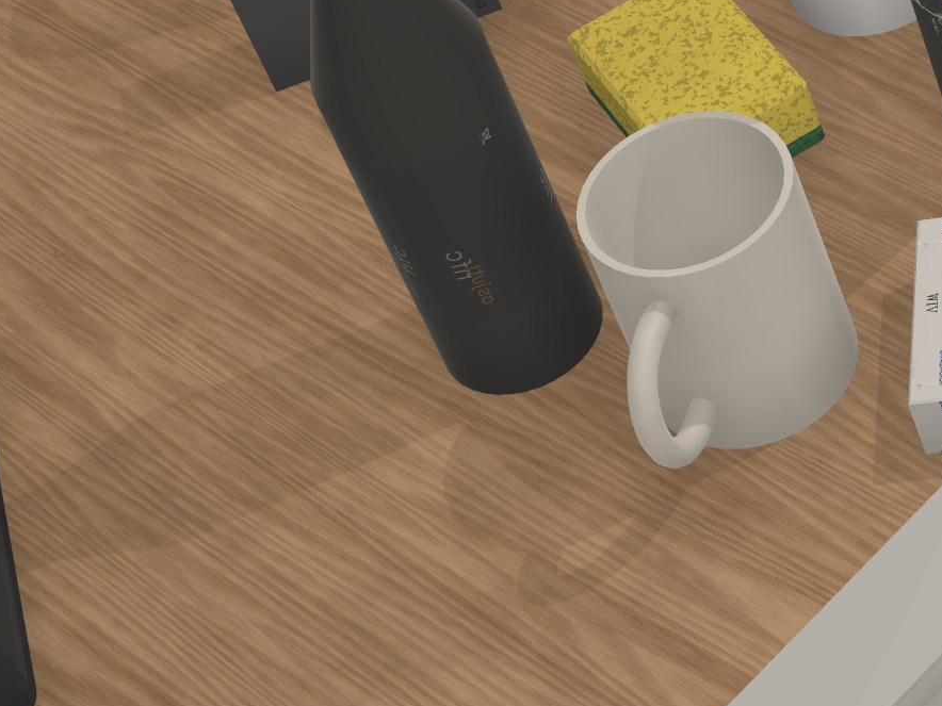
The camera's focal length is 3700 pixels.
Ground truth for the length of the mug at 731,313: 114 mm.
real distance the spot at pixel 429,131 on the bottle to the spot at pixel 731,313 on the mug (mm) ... 115
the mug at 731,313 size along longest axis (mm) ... 114
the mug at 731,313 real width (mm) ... 73
